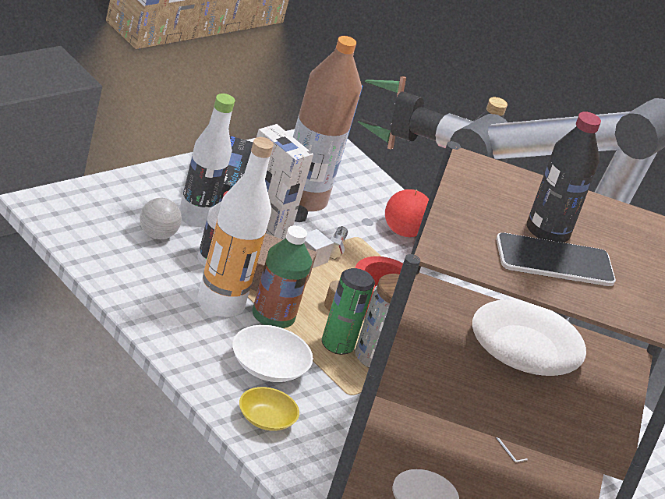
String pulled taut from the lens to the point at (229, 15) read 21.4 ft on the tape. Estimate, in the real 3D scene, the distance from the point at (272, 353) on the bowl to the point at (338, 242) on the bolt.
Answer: 1.2 ft
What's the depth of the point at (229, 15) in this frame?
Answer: 21.4 ft
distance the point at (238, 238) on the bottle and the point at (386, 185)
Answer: 2.2 ft
